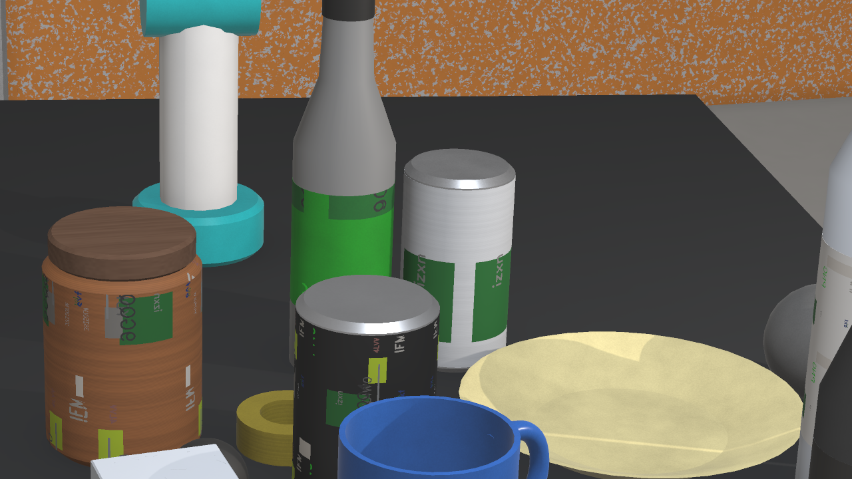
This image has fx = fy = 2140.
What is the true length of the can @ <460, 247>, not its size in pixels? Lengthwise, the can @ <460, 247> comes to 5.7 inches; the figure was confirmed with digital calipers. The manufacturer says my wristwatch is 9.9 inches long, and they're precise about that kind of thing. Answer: 5.7 inches.
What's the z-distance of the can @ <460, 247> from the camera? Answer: 53.3 inches.
